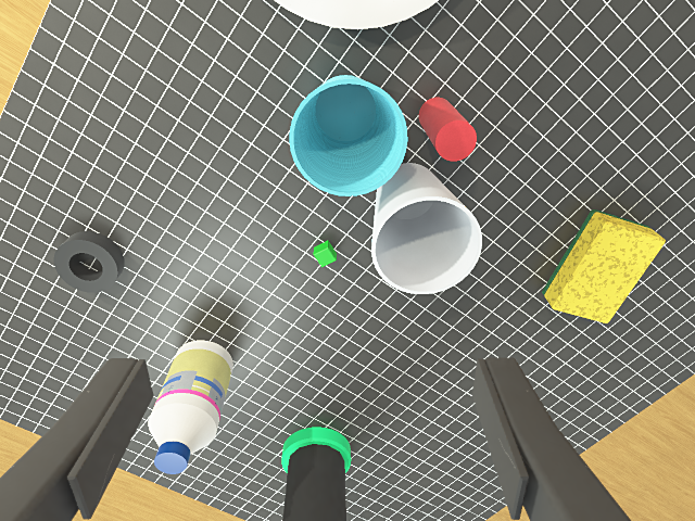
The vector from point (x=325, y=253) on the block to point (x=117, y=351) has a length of 27.5 centimeters.
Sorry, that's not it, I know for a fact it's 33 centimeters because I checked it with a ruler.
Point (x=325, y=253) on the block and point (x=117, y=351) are 33 centimeters apart.
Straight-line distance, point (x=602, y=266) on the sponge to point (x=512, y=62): 26.1 centimeters.
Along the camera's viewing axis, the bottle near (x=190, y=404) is 57.8 centimeters out.
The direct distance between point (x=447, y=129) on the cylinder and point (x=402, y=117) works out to 4.9 centimeters.
